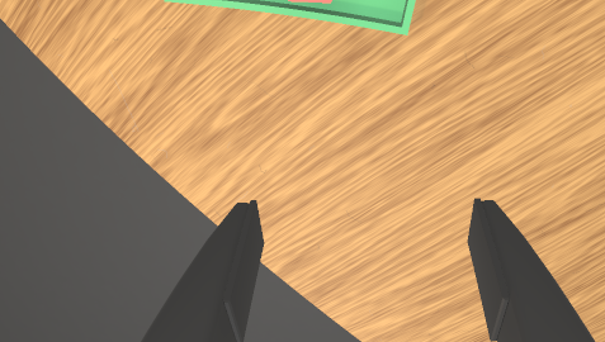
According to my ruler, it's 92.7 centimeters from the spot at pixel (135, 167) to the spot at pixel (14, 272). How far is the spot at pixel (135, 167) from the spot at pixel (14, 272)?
92.7 centimeters, going by the figure you gave.
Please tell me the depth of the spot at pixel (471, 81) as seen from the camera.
It's 27.4 centimeters away.
